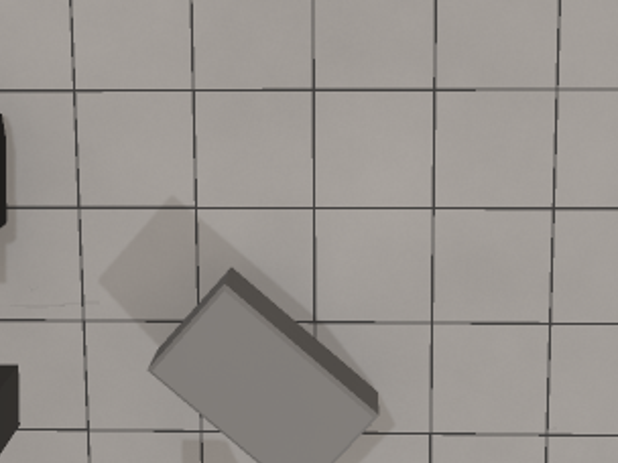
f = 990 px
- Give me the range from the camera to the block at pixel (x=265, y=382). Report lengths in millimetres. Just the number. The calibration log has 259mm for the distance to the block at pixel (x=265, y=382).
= 259
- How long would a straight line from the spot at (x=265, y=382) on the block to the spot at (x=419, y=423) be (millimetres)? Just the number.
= 48
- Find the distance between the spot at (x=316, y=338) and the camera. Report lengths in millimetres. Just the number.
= 274
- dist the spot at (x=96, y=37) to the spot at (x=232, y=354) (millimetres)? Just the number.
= 90
